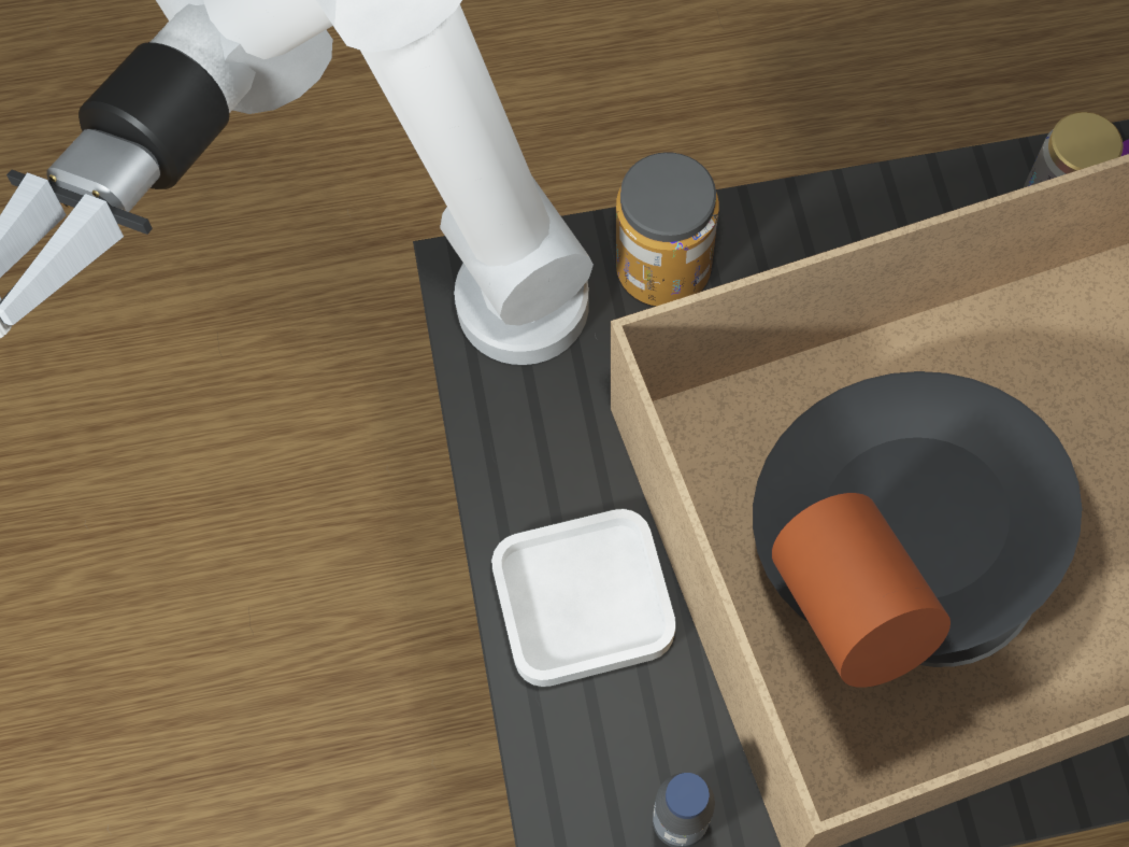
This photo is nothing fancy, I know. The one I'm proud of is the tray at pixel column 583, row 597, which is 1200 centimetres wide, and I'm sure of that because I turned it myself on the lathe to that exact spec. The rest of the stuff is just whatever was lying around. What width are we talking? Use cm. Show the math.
1200 centimetres can't be right, so I'll go by the picture.
Distance from the camera ≈ 125.7 cm
Opposite edges: (504, 617), (663, 577)
Size in the image = √((663 − 504)² + (617 − 577)²) = 164 px
Focal length ≈ 1570 px
Physical size = distance from the camera × size in the image ÷ focal length = 125.7 × 164 ÷ 1570 = 13.1 cm
